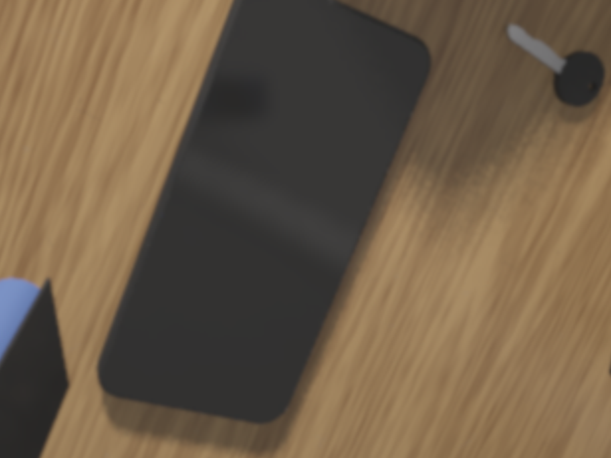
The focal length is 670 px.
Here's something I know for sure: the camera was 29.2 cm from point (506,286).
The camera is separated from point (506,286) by 29.2 cm.
